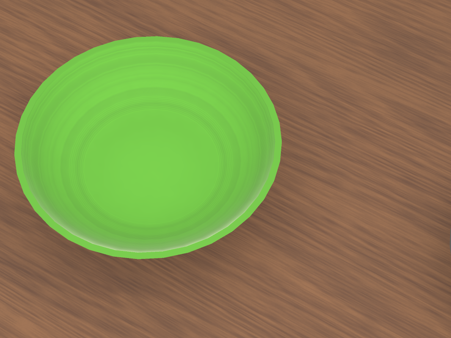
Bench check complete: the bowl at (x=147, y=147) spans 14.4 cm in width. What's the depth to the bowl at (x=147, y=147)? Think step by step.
Physical span = 14.4 cm (given)
Opposite edges: (14, 154), (281, 140)
Span in the image = sqrt((281 - 14)^2 + (154 - 140)^2) = 267 px
Focal length ≈ 840 px
Depth = focal length * physical span / span in the image = 840 * 14.4 / 267 = 45.3 cm
